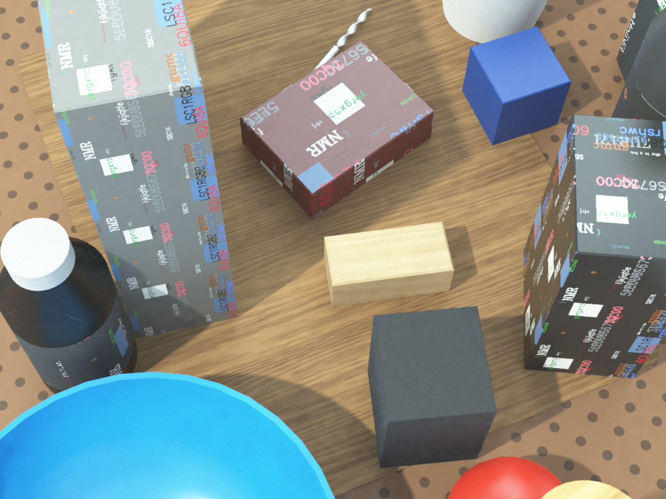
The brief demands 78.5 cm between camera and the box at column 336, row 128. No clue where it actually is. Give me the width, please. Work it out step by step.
Depth ≈ 64.1 cm
Endpoints: (270, 173), (402, 80)
Size in the image = sqrt((402 - 270)^2 + (173 - 80)^2) = 161 px
Focal length ≈ 1090 px
Real size = depth * size in the image / focal length = 64.1 * 161 / 1090 = 9.5 cm
